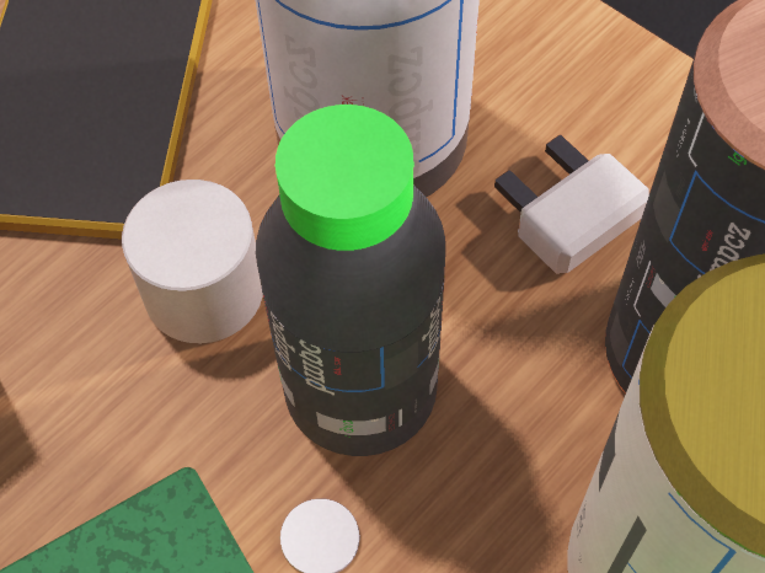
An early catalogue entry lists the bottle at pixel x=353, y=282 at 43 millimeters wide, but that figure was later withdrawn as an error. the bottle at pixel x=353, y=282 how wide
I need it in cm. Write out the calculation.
Depth ≈ 28.5 cm
Opposite edges: (261, 280), (443, 280)
Apparent size = 443 − 261 = 182 px
Focal length ≈ 1200 px
Physical size = depth × apparent size / focal length = 28.5 × 182 / 1200 = 4.3 cm
